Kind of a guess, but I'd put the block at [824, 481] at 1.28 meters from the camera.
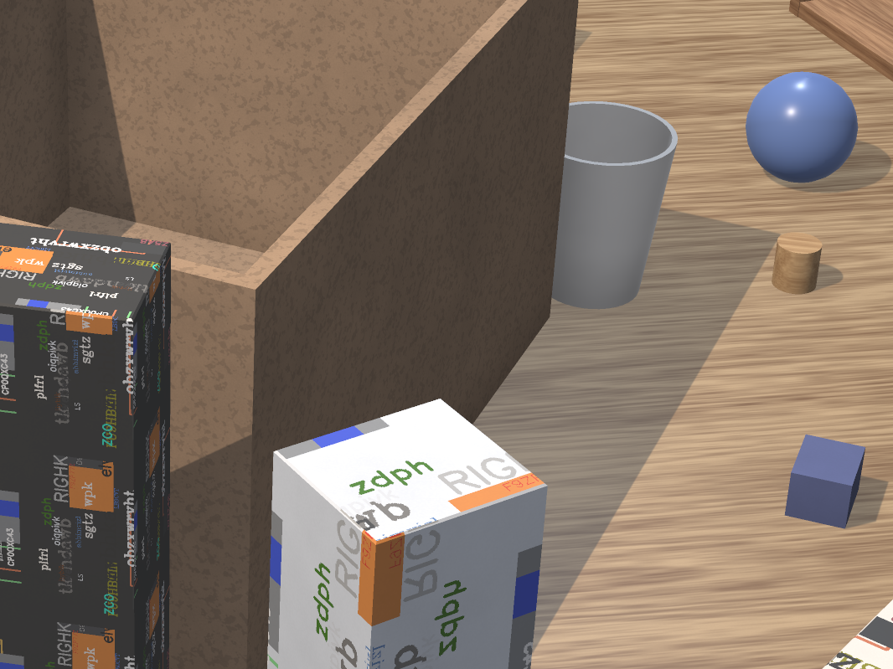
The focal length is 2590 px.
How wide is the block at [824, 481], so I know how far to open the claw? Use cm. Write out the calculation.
Depth ≈ 124.2 cm
Endpoints: (790, 474), (858, 488)
Apparent span = sqrt((858 - 790)^2 + (488 - 474)^2) = 69 px
Physical span = depth * apparent span / focal length = 124.2 * 69 / 2590 = 3.3 cm
